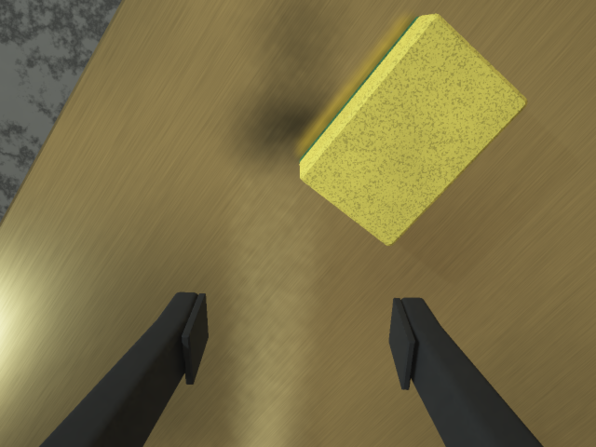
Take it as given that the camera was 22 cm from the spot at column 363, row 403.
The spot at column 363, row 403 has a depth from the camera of 22 cm.
